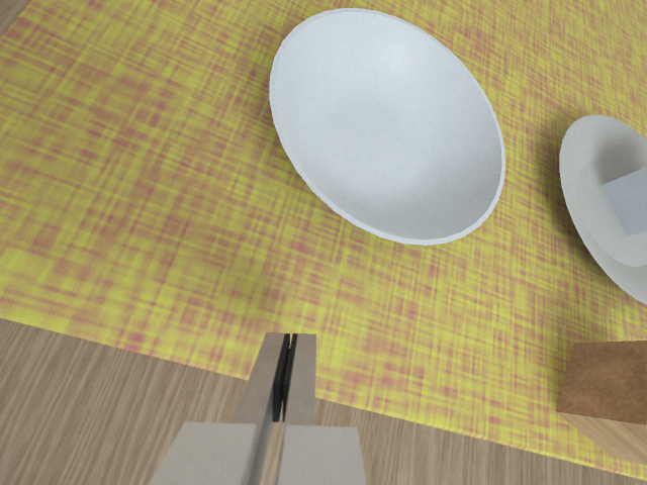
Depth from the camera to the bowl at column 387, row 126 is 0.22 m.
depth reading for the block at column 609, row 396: 0.188 m
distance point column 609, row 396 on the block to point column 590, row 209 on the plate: 0.141 m
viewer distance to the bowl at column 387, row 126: 0.22 m
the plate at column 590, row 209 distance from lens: 0.267 m
